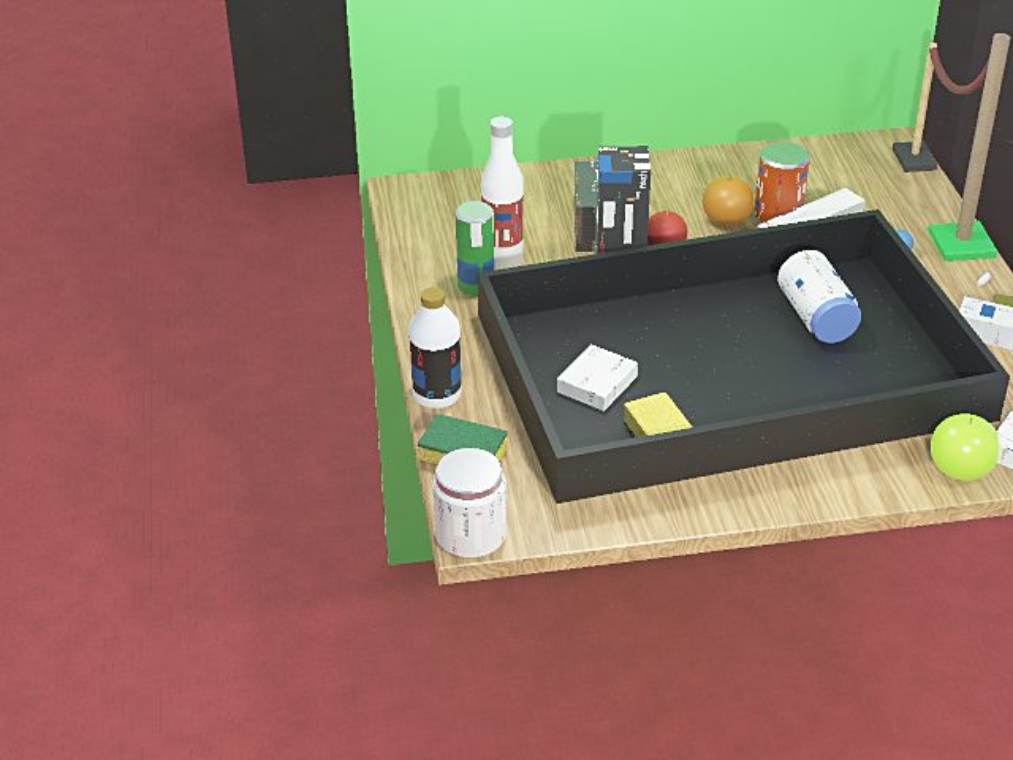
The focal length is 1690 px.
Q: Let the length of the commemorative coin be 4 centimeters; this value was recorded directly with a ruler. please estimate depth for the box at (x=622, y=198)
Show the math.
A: Real size ≈ 14.8 cm
Edges: (621, 250), (624, 145)
Size in the image = √((624 - 621)² + (250 - 145)²) = 105 px
Depth = focal length × real size / size in the image = 1690 × 14.8 / 105 = 238.2 cm
